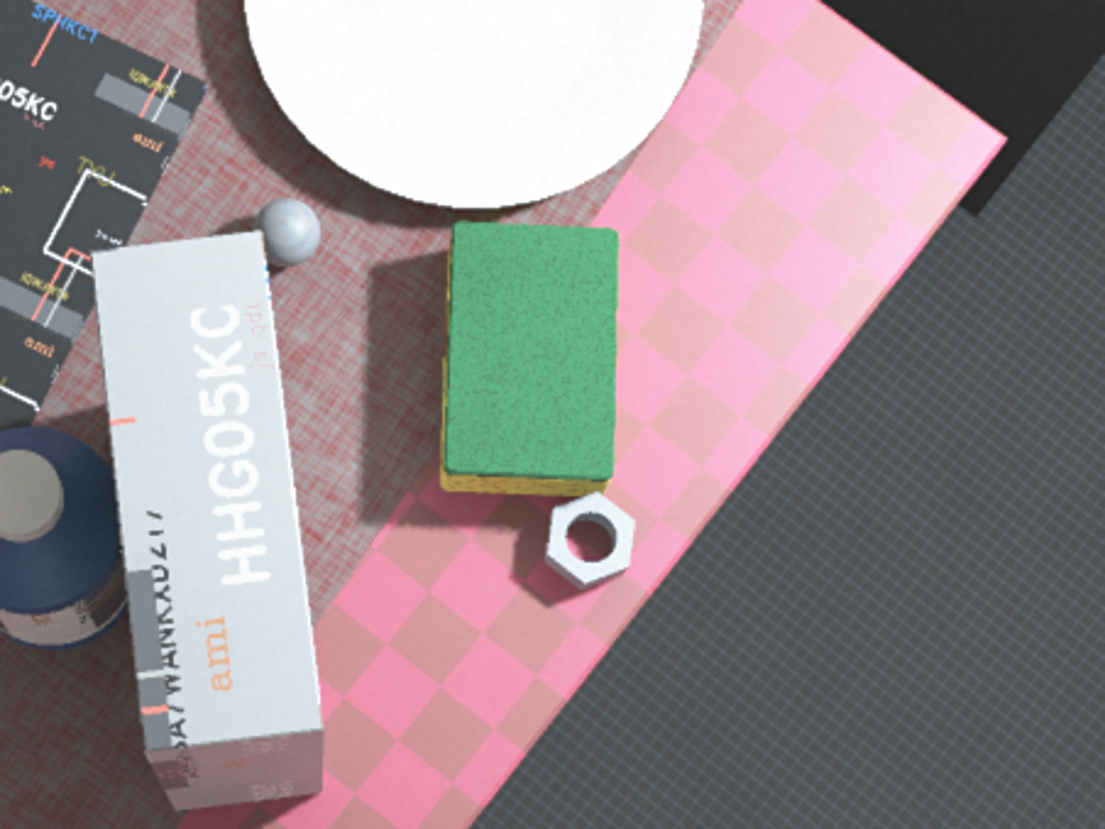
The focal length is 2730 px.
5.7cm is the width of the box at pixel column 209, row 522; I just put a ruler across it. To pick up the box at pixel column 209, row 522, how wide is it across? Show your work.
Actual size ≈ 5.7 cm (from the question)
There's nothing to calculate: the width is 5.7 cm.
